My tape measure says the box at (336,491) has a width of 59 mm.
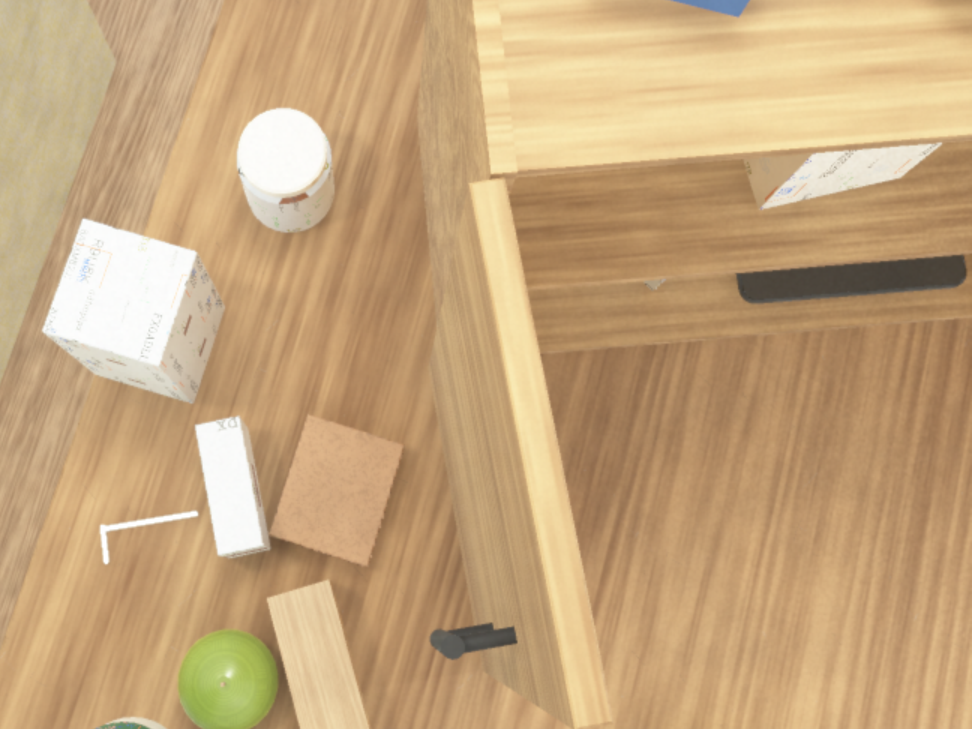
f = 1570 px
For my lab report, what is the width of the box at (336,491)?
59 mm
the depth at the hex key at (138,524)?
about 922 mm
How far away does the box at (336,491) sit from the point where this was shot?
about 908 mm
